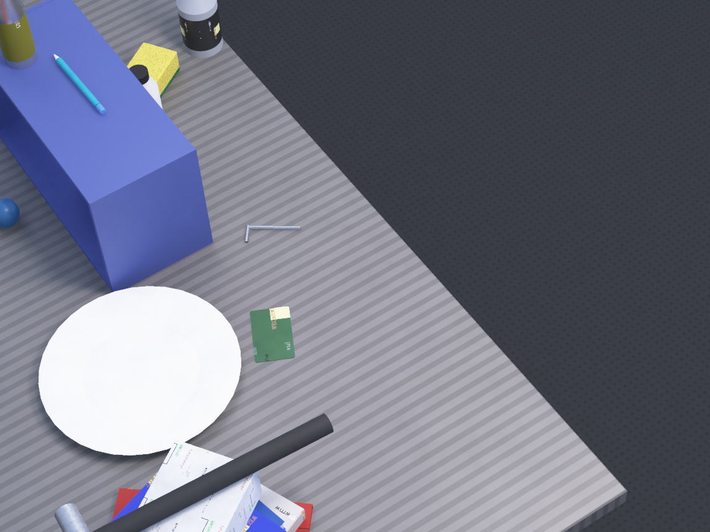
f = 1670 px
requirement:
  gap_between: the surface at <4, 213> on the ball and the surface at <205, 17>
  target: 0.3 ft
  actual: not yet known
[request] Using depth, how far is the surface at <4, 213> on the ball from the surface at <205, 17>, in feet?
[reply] 1.4
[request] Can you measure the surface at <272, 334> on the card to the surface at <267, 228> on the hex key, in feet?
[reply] 0.6
